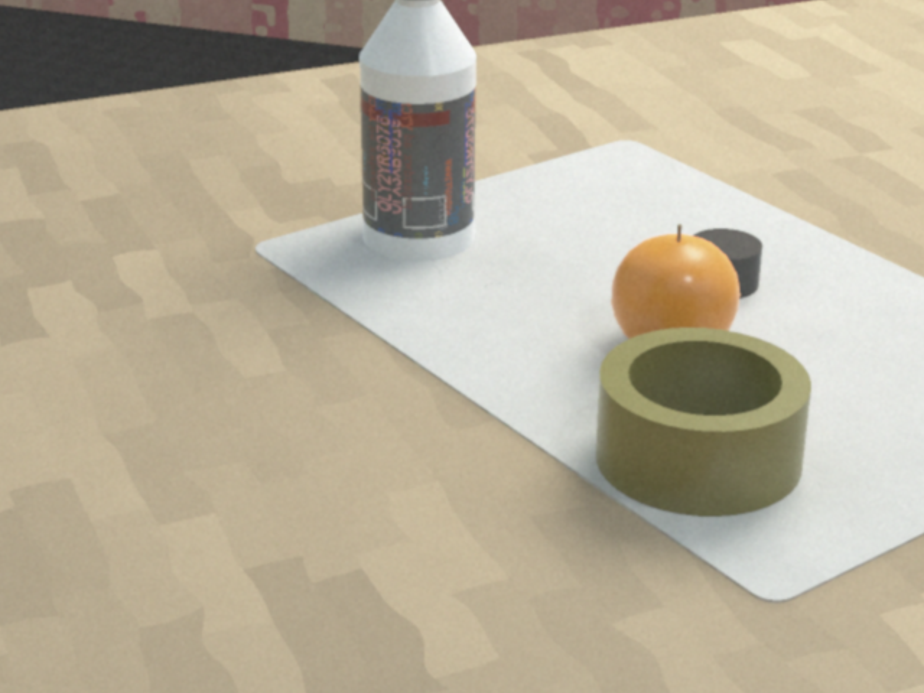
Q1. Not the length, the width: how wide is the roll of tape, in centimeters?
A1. The width of the roll of tape is 10 cm.

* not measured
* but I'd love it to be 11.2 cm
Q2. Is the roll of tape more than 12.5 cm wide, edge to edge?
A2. no

